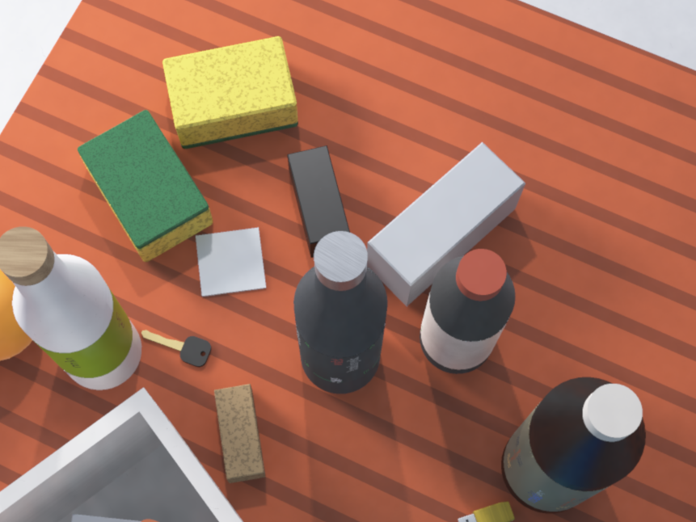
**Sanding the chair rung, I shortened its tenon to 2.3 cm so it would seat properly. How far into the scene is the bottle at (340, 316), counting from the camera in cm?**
approximately 68.9 cm

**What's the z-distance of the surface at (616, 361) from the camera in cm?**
approximately 85.7 cm

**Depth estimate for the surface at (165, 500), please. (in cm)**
approximately 81.9 cm

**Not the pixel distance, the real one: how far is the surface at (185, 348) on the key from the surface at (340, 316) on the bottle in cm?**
approximately 20.5 cm

